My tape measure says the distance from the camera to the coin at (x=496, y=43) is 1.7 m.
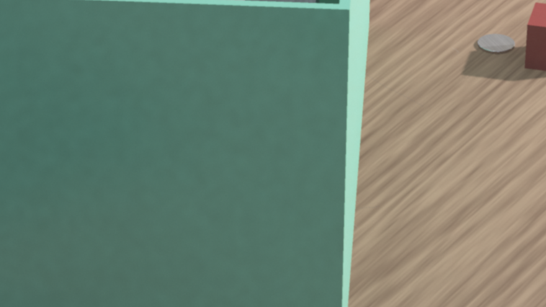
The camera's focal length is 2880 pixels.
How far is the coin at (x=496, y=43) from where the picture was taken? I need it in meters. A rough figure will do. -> 1.7
